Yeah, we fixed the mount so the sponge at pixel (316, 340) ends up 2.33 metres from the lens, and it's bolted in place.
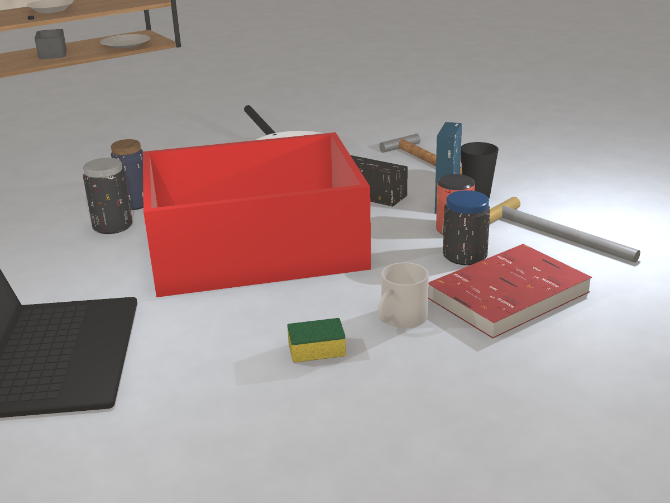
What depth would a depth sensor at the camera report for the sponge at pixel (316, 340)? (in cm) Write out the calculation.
Depth = 233.0 cm, as given
So the depth is 233.0 cm.
